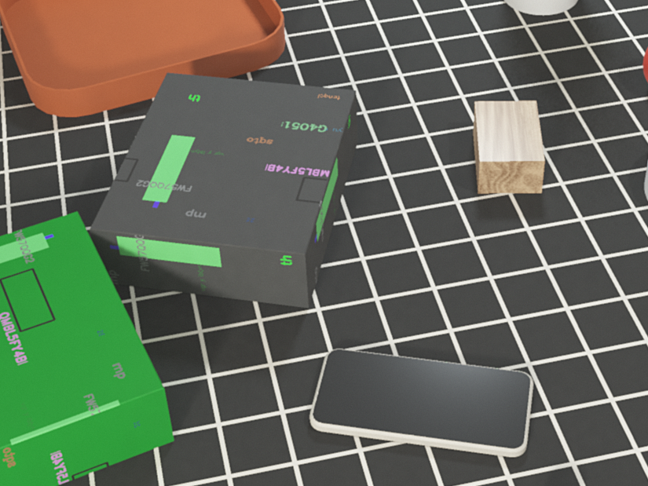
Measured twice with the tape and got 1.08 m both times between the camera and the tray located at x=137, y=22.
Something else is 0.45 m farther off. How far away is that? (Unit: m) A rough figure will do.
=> Going by the figure you gave, it's 1.53 m.
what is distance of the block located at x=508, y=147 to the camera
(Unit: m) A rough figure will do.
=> Depth: 0.9 m.
